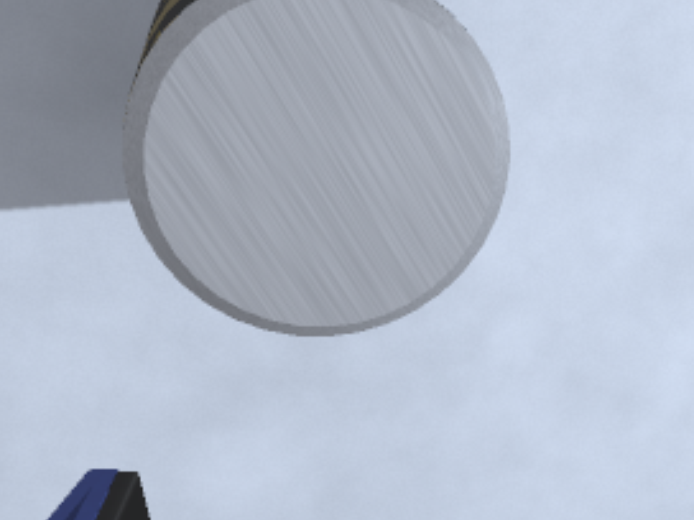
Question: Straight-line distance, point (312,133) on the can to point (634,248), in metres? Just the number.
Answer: 0.171

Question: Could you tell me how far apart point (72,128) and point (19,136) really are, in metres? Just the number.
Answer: 0.014

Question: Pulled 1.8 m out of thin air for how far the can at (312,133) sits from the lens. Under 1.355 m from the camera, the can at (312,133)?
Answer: yes

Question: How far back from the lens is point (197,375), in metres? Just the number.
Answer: 0.338

